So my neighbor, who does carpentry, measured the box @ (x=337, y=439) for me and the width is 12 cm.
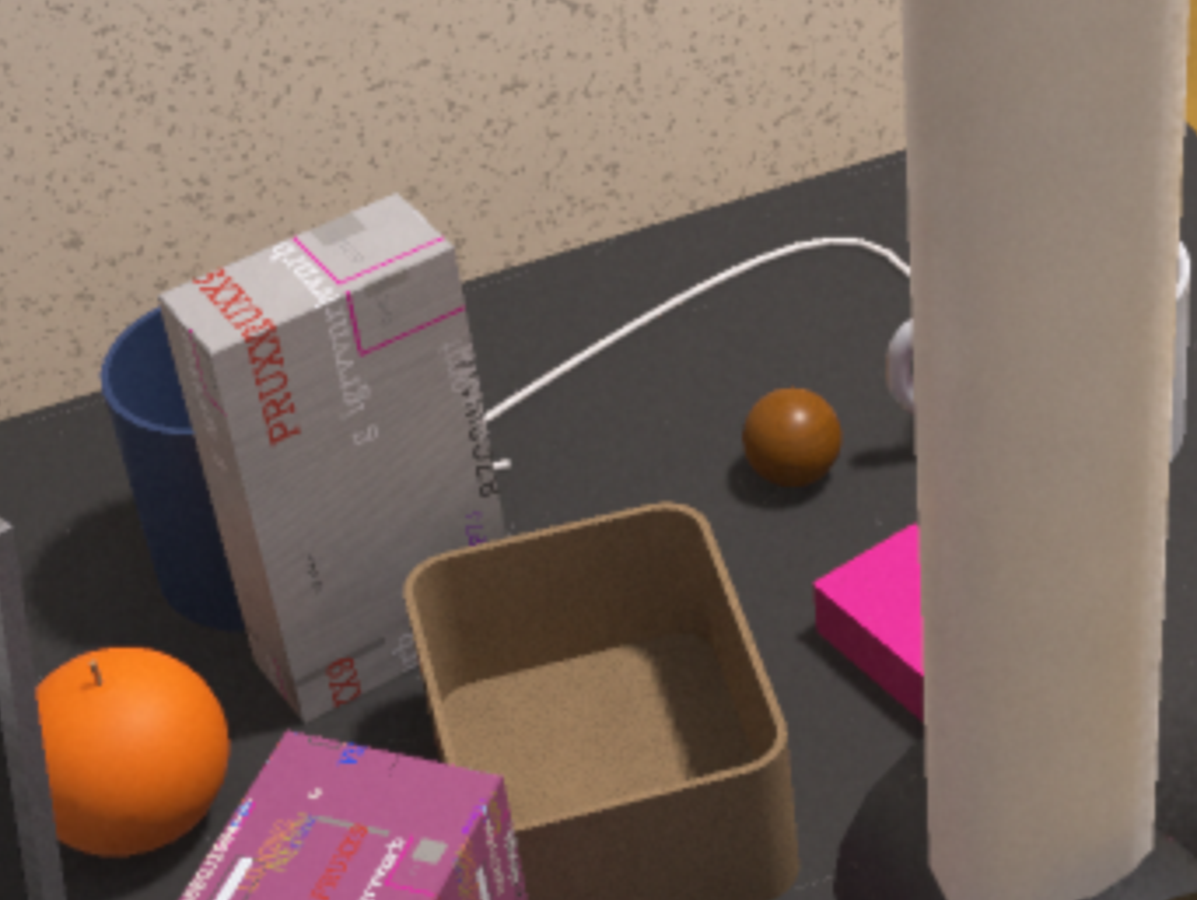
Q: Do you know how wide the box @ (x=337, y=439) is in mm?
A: Based on your figure, 120 millimeters.
